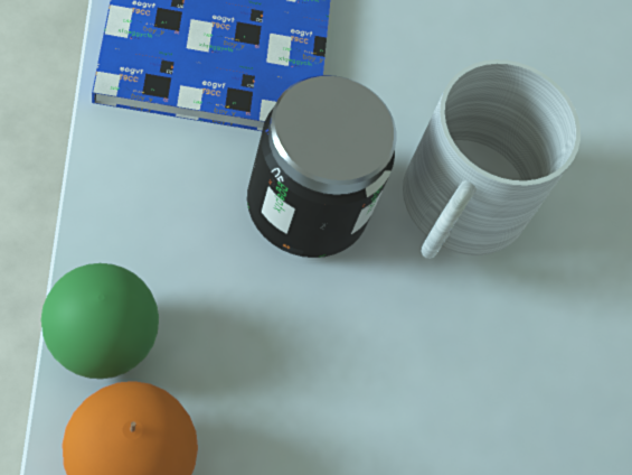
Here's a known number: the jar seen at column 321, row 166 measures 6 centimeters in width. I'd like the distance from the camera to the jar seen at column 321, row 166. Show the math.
True size = 6.0 cm (your figure)
Edge pixels: (257, 150), (385, 182)
Size in the image = √((385 - 257)² + (182 - 150)²) = 132 px
Focal length ≈ 1210 px
Distance = focal length · true size / size in the image = 1210 · 6.0 / 132 = 55.0 cm
